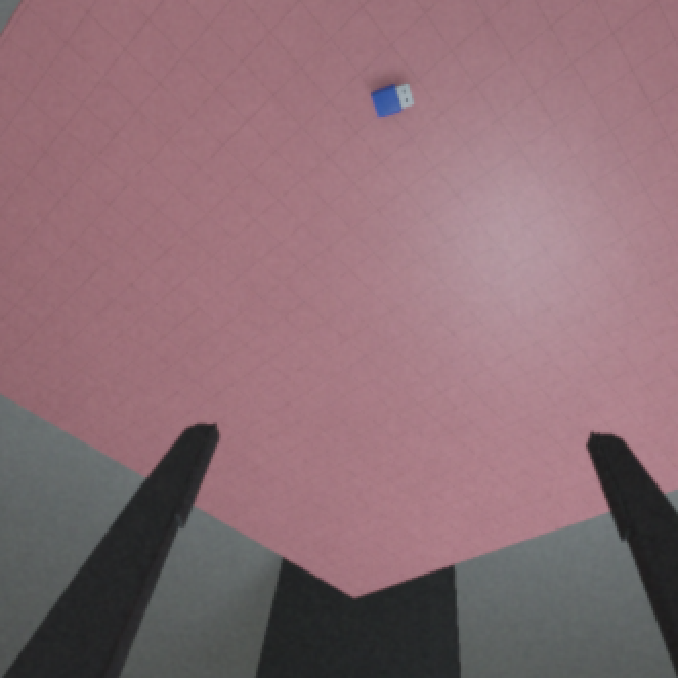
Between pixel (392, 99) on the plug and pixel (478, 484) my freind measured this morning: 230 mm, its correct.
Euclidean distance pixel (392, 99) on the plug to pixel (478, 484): 230 mm.
